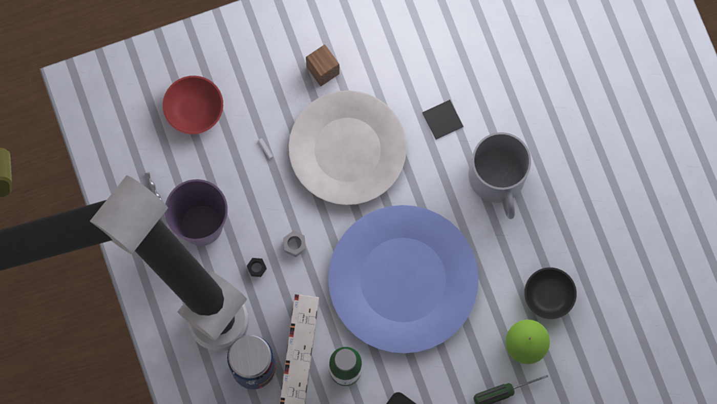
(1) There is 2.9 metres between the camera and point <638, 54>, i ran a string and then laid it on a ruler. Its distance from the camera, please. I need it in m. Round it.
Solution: 2.9 metres
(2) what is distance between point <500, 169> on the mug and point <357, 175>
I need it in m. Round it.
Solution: About 0.2 metres
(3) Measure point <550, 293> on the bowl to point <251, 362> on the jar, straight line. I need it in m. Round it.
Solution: About 0.5 metres
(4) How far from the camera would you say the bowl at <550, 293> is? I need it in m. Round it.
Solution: About 2.8 metres
